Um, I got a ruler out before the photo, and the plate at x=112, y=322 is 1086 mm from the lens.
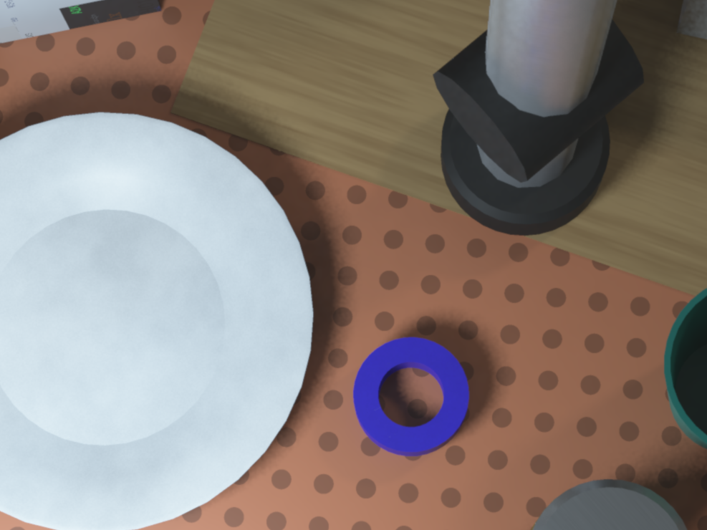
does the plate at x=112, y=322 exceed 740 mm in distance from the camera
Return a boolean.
True

